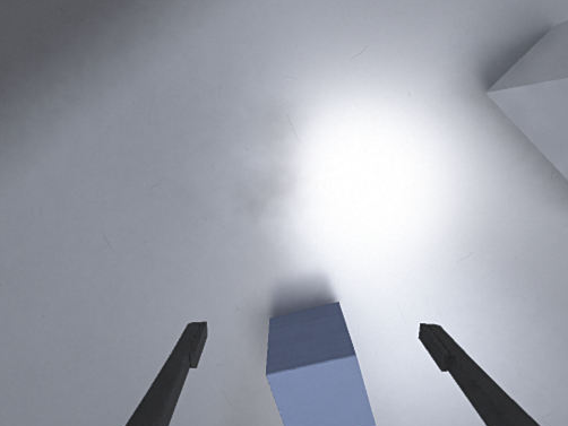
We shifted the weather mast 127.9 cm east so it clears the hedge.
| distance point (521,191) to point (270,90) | 17.5 cm |
